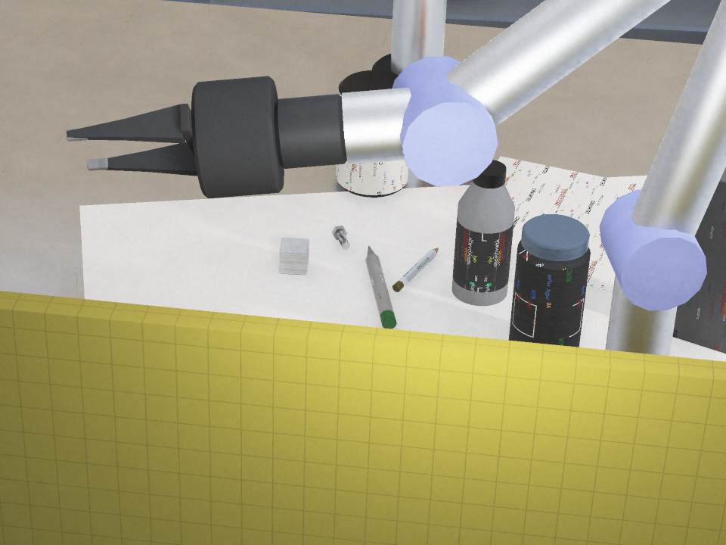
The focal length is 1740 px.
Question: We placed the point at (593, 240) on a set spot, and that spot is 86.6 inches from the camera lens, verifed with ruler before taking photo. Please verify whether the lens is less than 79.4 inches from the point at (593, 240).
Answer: No

